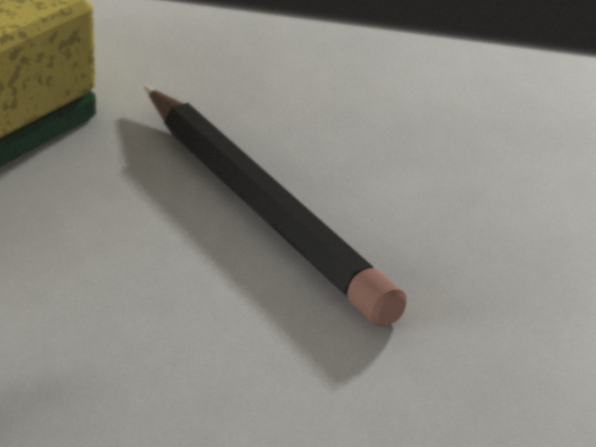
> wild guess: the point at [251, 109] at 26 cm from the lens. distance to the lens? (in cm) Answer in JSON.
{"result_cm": 34.9}
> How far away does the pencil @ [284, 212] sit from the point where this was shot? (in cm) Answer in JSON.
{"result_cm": 30.2}
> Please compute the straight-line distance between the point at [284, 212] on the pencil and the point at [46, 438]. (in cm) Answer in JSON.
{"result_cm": 7.1}
